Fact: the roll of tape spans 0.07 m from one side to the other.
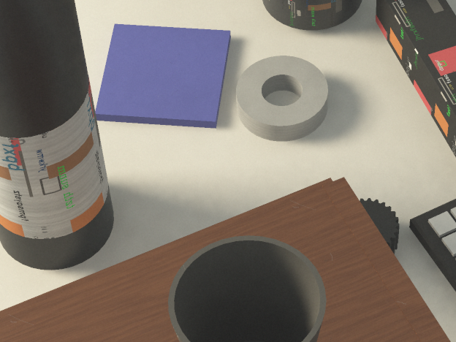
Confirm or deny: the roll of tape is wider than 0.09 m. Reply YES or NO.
NO

